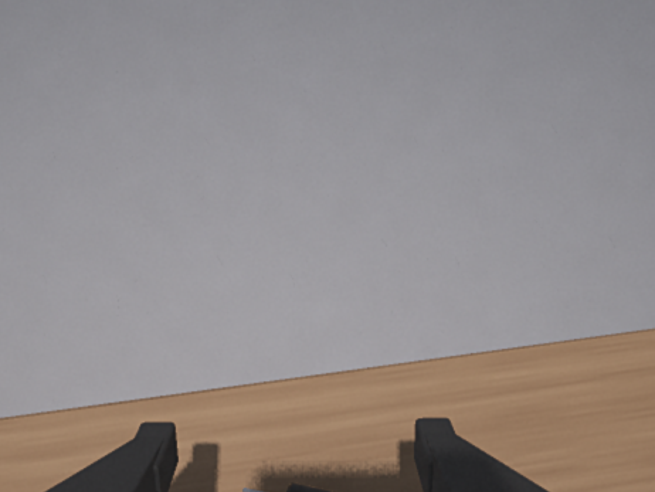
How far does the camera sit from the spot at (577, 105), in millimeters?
1392mm
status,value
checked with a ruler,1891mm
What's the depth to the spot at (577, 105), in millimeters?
1891mm
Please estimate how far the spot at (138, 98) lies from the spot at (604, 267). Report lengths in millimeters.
1309mm
